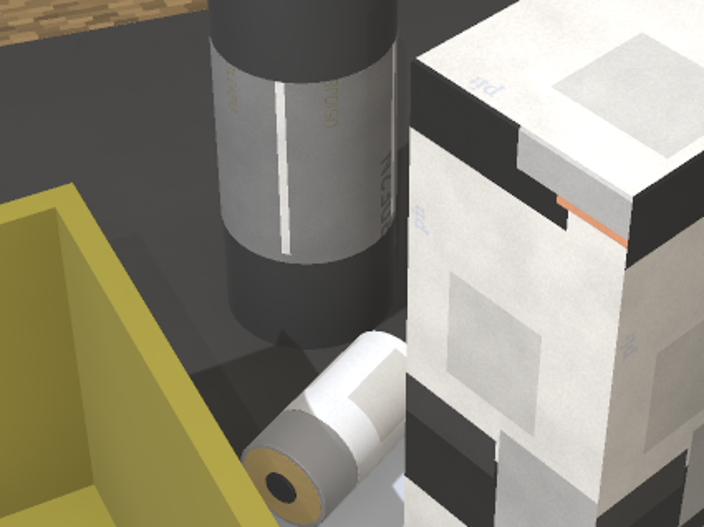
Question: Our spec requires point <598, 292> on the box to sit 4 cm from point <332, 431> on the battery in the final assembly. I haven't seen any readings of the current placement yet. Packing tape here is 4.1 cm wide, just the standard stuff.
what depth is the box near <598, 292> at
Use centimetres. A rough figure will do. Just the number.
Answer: 46

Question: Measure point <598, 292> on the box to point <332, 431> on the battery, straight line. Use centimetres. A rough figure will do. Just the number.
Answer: 17

